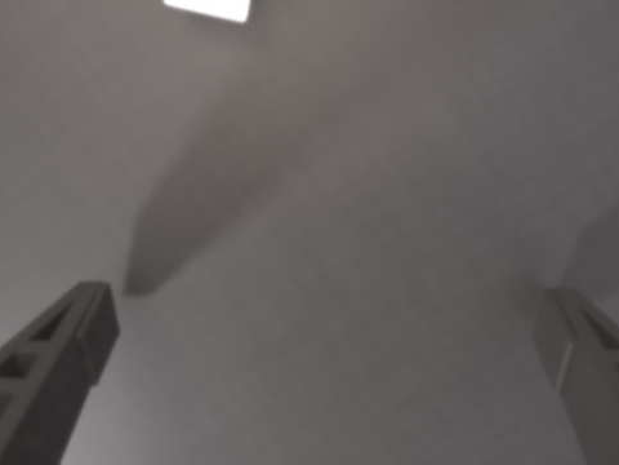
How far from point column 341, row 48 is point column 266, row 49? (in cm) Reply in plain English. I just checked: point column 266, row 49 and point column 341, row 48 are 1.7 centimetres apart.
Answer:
The segment joining point column 266, row 49 and point column 341, row 48 has a length of 1.7 centimetres.
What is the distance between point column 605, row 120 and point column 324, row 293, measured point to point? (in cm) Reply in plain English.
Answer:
From point column 605, row 120 to point column 324, row 293 it is 7.7 centimetres.
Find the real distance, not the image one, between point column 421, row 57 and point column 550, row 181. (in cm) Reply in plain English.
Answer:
Measured in 3D, the distance from point column 421, row 57 to point column 550, row 181 is 4.2 centimetres.
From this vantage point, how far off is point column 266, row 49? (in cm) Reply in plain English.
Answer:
Along the camera's viewing axis, point column 266, row 49 is 14.1 centimetres out.
